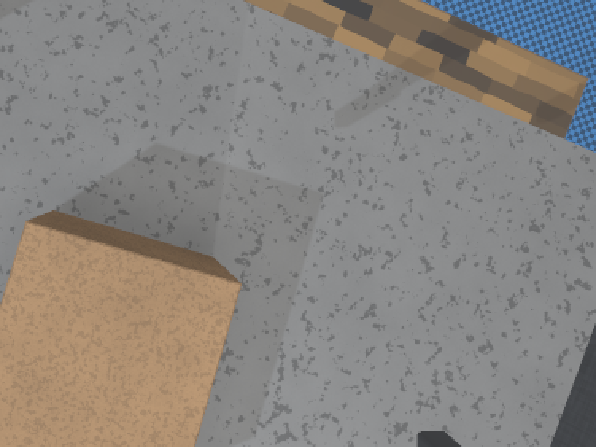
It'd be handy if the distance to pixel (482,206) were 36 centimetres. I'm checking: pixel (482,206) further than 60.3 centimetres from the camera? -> No.
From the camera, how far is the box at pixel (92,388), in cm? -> Approx. 25.9 centimetres.
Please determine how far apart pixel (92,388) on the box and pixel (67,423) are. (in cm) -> Approx. 1.9 centimetres.
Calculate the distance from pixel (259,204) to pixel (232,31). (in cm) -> Approx. 11 centimetres.
